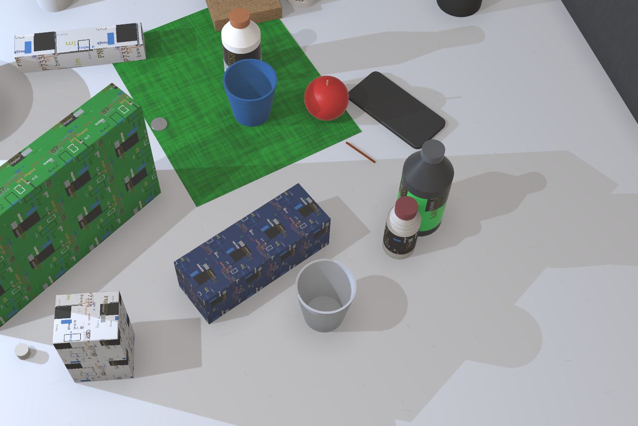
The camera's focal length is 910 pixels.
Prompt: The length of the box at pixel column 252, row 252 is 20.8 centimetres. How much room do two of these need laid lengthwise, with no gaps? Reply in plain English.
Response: It works out to 41.6 centimetres.

